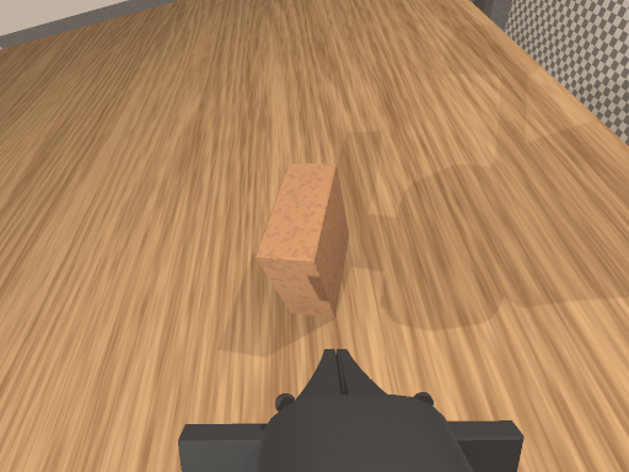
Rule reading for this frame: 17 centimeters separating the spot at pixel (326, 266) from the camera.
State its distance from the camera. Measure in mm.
170 mm
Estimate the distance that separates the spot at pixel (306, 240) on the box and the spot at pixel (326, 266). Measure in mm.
about 25 mm
